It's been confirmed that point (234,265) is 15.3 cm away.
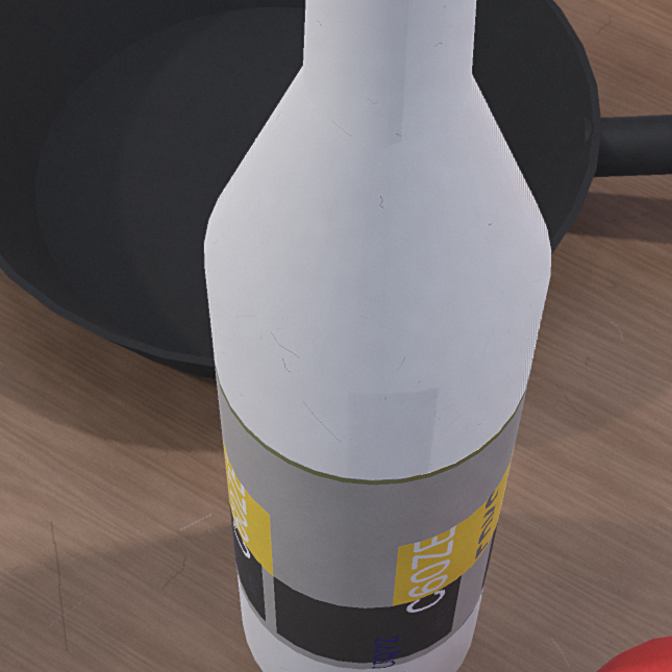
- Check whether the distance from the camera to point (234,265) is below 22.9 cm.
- Yes
